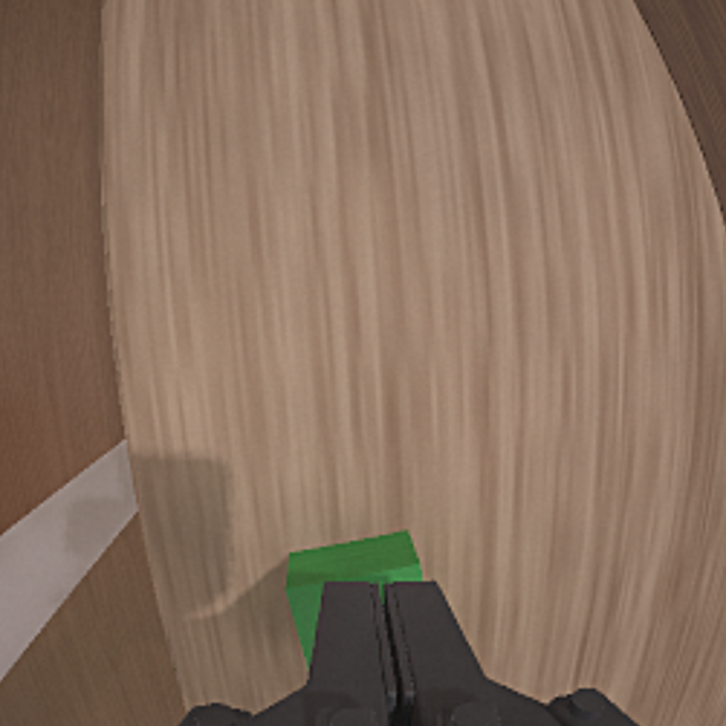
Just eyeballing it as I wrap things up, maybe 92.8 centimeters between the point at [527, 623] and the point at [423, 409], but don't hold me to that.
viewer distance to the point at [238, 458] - 11.8 centimeters
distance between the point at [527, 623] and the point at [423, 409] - 6.9 centimeters
